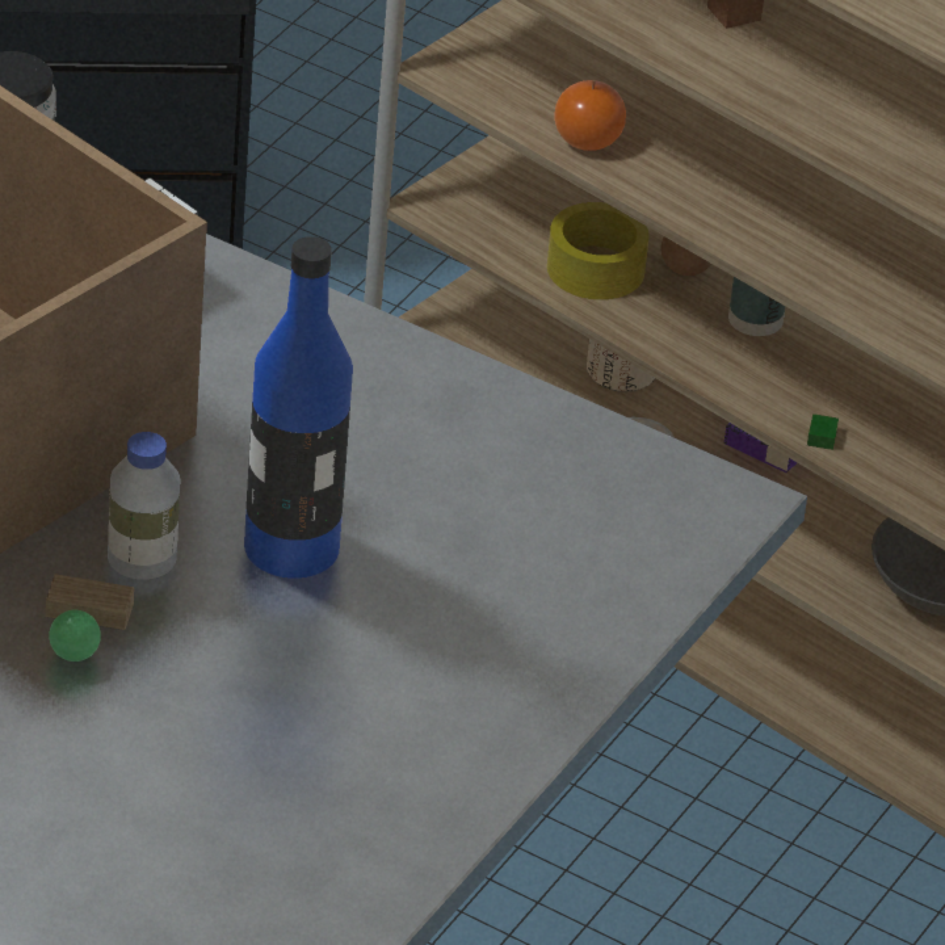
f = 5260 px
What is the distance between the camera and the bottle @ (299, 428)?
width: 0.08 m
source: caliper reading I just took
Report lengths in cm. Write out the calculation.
Real size = 8.0 cm (your figure)
Opposite edges: (252, 403), (350, 411)
Apparent size = sqrt((350 - 252)^2 + (411 - 403)^2) = 98 px
Distance from the camera = focal length * real size / apparent size = 5260 * 8.0 / 98 = 429.4 cm
